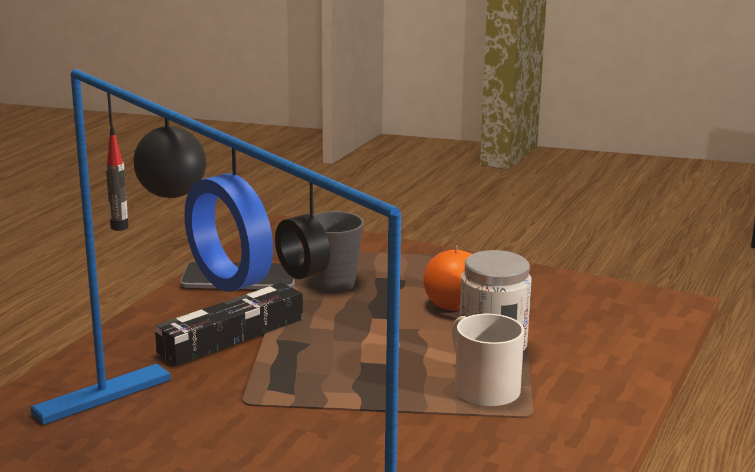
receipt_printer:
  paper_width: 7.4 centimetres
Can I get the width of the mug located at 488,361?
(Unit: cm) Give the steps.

Distance: about 136.7 cm
Endpoints: (456, 359), (522, 359)
Size in the image = 522 - 456 = 66 px
Focal length: about 1220 px
Actual size = distance * size in the image / focal length = 136.7 * 66 / 1220 = 7.4 cm
